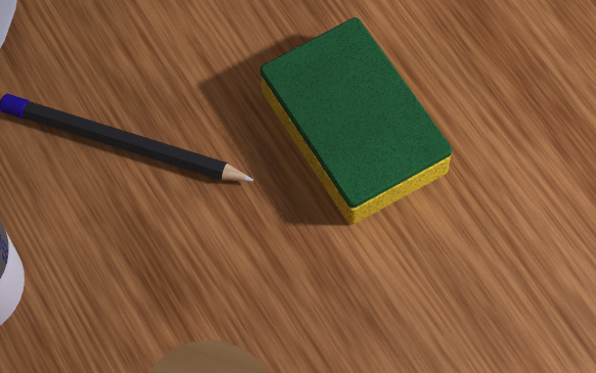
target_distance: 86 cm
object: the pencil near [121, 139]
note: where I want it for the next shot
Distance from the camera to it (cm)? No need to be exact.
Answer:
73 cm
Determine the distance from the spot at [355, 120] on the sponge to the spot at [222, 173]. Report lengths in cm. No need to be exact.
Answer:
7 cm
